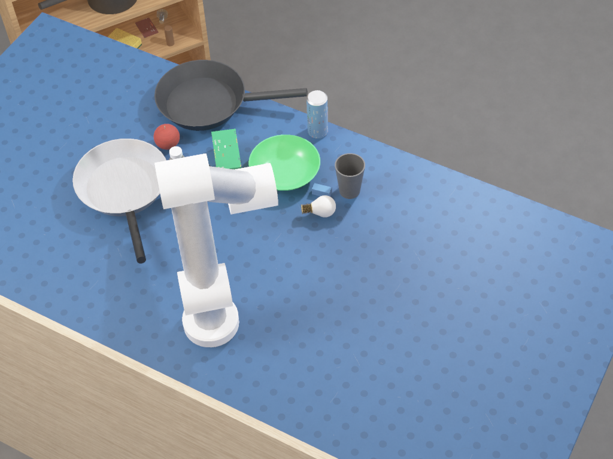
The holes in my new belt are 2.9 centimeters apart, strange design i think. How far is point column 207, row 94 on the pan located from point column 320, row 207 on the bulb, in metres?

Around 0.52 meters.

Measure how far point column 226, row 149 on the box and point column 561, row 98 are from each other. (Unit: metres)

My estimate is 1.85 meters.

